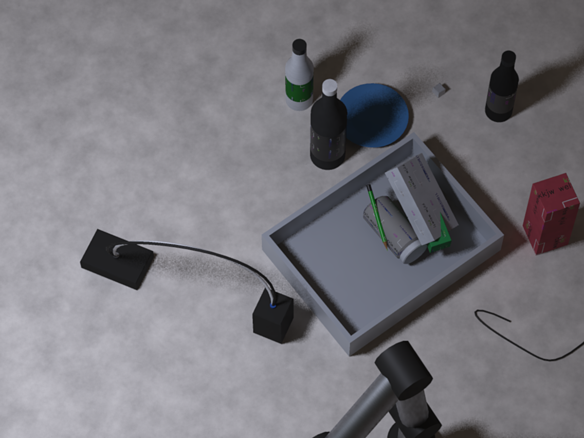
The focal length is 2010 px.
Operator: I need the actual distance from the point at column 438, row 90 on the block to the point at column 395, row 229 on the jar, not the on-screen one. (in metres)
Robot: about 0.38 m
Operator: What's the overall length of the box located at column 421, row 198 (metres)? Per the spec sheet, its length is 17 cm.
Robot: 0.17 m
